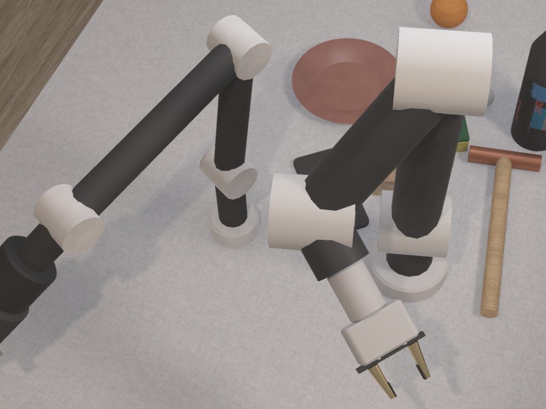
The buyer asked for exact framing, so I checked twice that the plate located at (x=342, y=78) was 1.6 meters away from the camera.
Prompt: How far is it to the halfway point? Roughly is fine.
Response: It works out to 0.8 meters.

